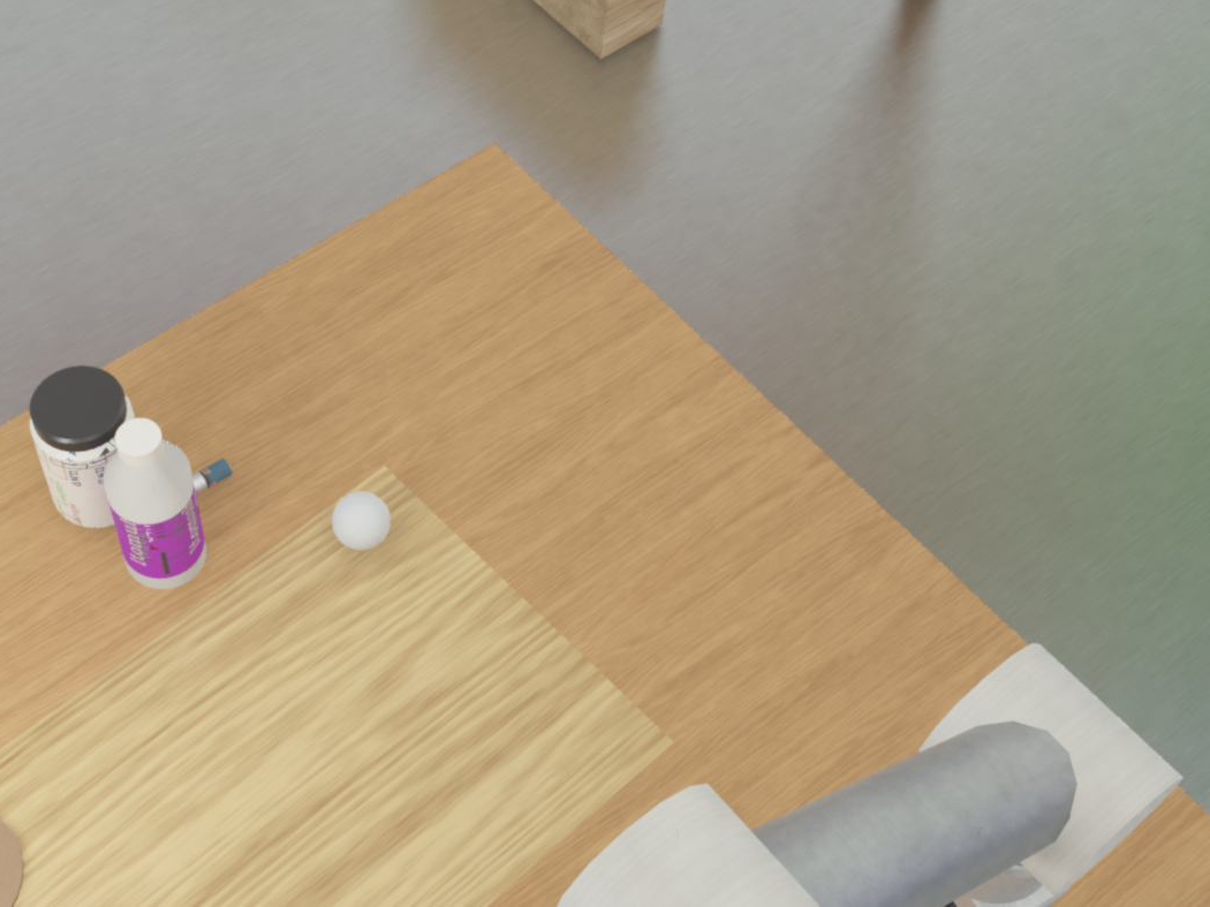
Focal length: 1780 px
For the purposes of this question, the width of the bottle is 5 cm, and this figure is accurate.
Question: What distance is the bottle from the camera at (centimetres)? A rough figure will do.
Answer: Measured from the camera, the bottle is 103 cm away.

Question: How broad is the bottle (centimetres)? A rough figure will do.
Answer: Edge to edge, the bottle spans 5 cm.

